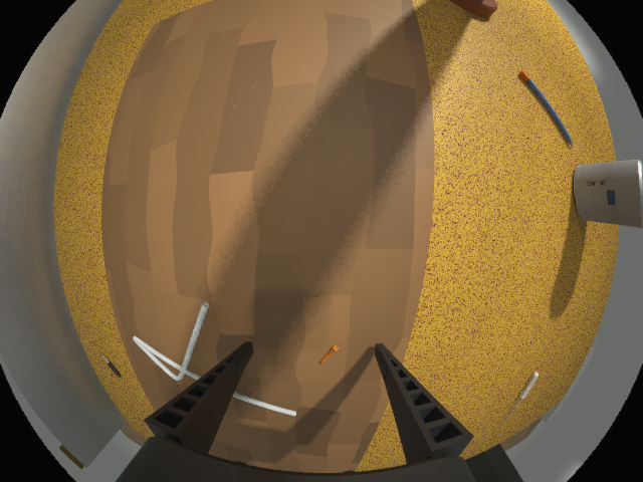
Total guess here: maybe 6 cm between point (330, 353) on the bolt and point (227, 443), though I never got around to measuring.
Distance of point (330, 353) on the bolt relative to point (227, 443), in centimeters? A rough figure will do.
about 24 cm

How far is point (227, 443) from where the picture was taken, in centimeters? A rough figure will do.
about 18 cm

